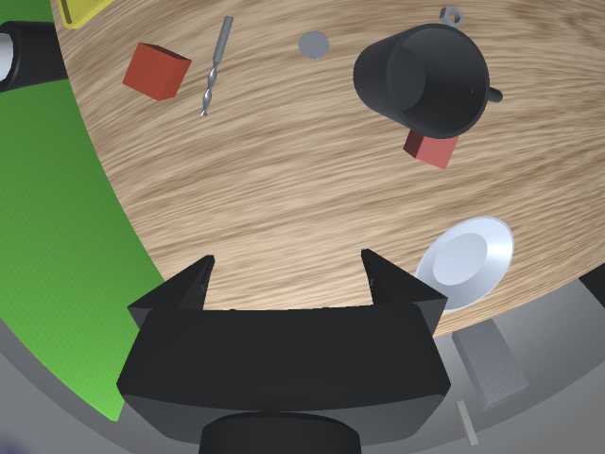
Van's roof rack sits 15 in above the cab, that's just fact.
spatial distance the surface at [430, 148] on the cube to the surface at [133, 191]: 12 in
